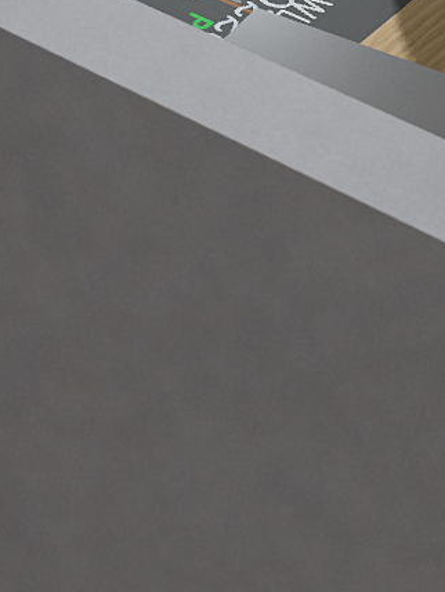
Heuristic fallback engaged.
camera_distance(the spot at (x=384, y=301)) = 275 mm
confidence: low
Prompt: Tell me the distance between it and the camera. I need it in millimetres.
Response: approximately 237 mm

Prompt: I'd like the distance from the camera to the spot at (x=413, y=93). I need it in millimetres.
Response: approximately 403 mm

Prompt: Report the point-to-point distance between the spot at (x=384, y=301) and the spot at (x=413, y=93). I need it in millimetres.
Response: approximately 176 mm

